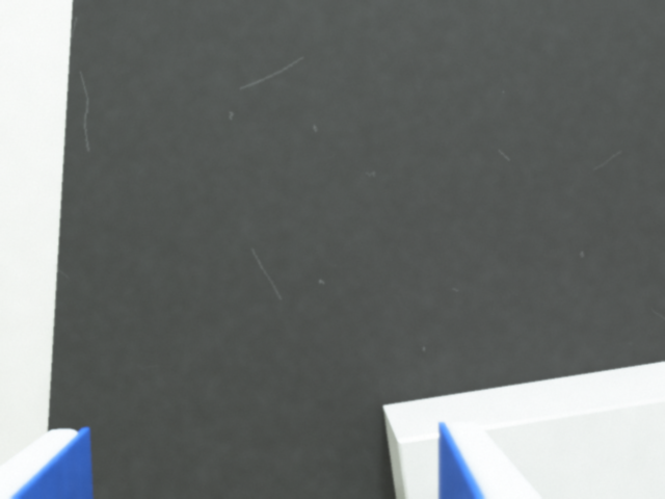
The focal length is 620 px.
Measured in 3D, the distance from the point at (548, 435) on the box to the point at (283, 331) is 9 cm.
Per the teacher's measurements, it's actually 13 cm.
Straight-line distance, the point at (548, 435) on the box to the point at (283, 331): 13 cm.
